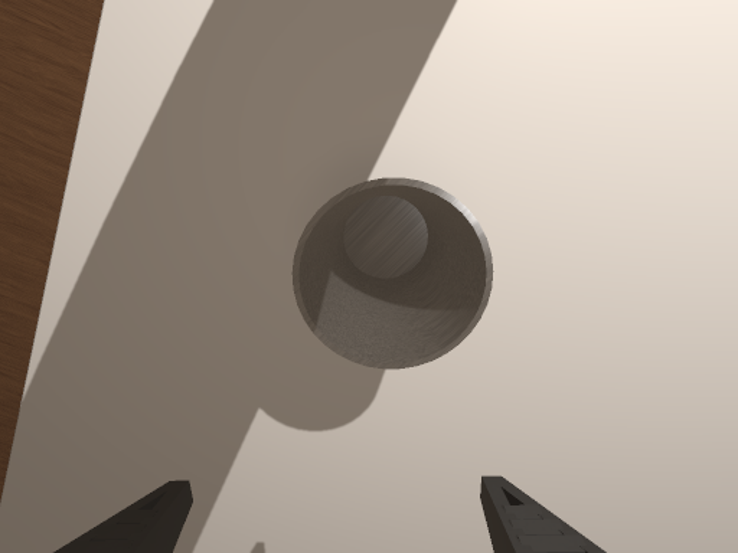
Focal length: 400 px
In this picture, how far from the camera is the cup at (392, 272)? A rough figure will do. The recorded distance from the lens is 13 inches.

13 inches

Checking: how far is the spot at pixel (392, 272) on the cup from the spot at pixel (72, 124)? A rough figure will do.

Roughly 60 inches

